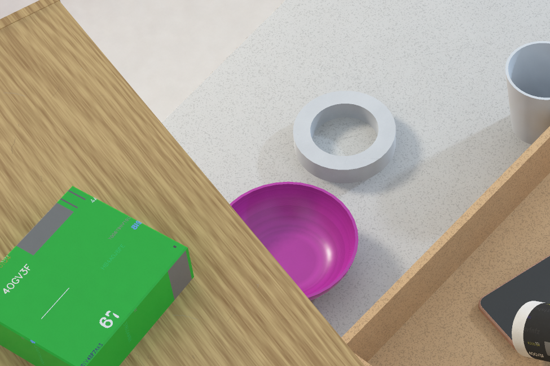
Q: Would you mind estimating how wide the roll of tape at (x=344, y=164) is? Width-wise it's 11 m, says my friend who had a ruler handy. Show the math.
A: 11 m can't be right, so I'll go by the picture.
Distance: about 155.6 cm
Endpoints: (293, 136), (395, 136)
Size in the image = 395 - 293 = 102 px
Focal length: about 1410 px
True size = distance * size in the image / focal length = 155.6 * 102 / 1410 = 11.3 cm
